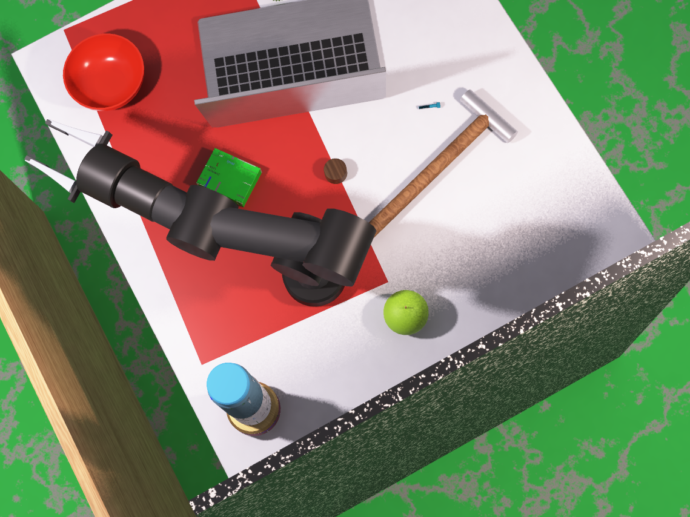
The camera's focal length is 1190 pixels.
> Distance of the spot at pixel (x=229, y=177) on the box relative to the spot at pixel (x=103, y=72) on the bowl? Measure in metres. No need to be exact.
0.3m
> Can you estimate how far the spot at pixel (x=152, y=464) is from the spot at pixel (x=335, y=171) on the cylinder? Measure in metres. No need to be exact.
0.8m
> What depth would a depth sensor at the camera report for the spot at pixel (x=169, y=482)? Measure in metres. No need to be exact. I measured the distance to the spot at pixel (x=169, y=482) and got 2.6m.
2.6m
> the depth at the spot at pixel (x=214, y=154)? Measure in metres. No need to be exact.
2.1m
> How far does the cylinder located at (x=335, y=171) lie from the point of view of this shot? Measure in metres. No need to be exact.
2.1m
